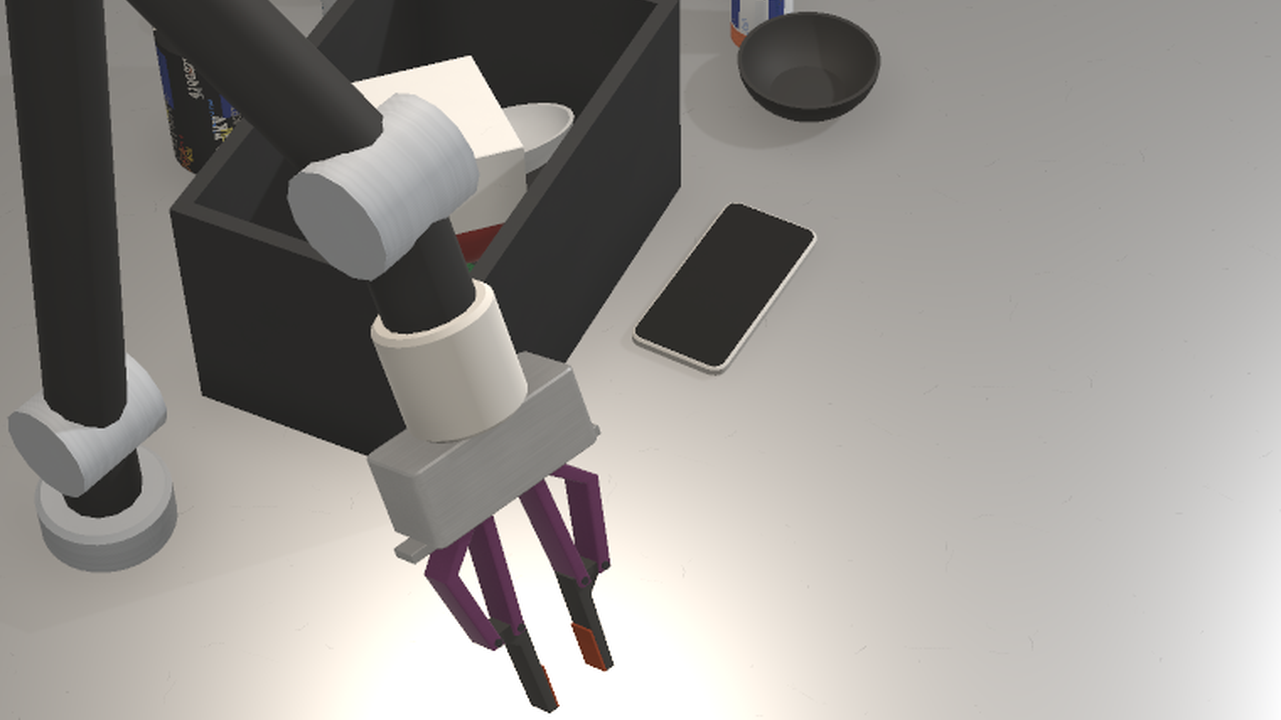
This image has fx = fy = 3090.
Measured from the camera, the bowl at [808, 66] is 217 cm away.
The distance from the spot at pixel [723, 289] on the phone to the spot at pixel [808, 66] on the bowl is 23 cm.
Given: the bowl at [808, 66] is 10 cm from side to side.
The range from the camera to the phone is 209 cm.
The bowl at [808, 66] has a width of 10 cm.
